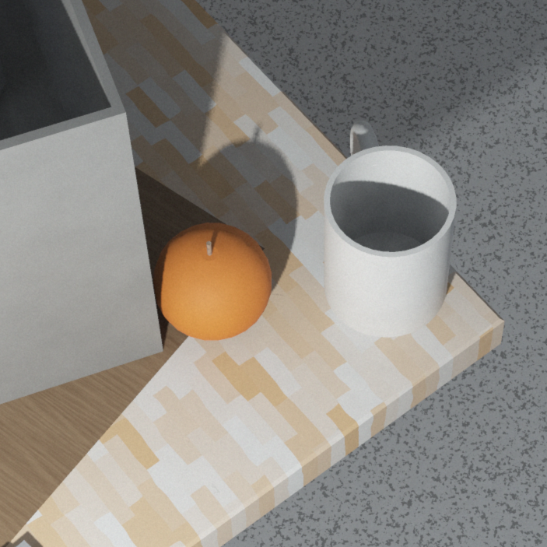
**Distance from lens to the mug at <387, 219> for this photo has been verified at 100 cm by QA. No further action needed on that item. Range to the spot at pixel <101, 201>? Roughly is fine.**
85 cm

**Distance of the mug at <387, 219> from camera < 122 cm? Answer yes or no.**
yes

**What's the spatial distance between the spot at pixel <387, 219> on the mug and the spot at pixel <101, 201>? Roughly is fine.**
21 cm

